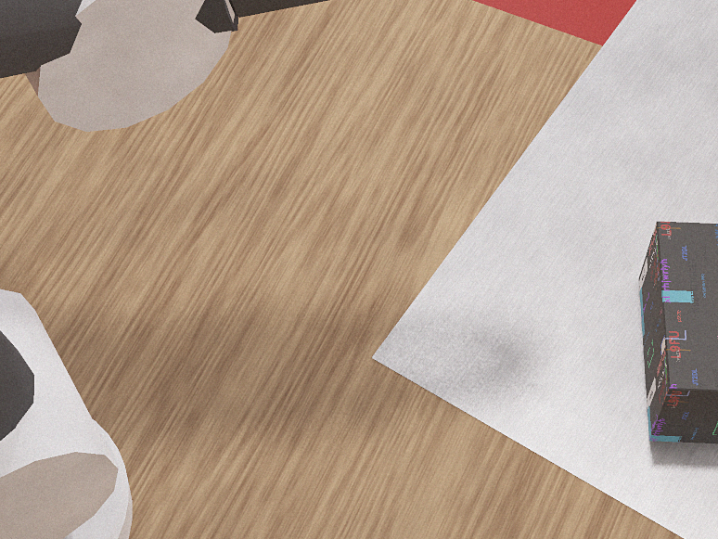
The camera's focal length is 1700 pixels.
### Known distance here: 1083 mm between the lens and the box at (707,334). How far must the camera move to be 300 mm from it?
783 mm

